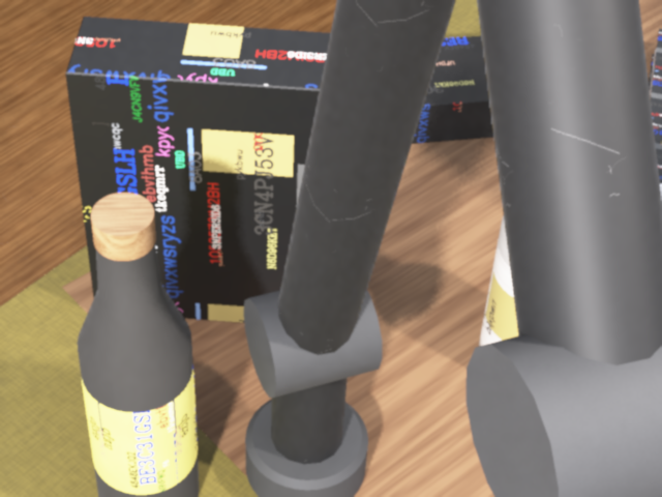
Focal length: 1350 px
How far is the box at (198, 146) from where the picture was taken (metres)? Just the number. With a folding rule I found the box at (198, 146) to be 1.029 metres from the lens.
1.029
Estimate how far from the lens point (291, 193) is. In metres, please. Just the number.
1.058
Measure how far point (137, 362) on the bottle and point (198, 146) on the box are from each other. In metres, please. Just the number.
0.211
